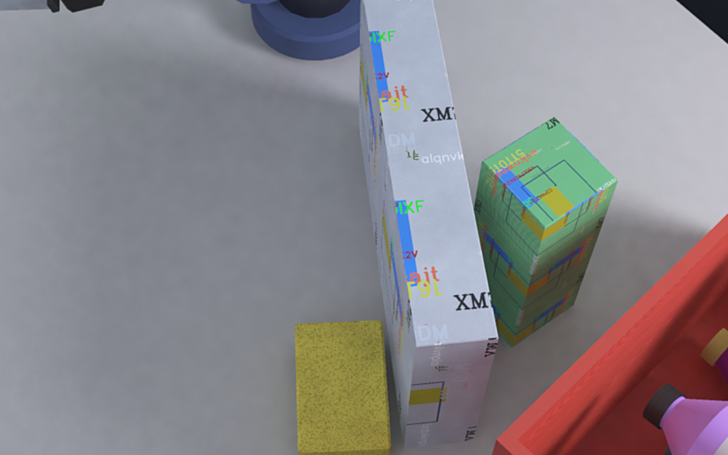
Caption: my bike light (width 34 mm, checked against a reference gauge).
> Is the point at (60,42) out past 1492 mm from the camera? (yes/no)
No
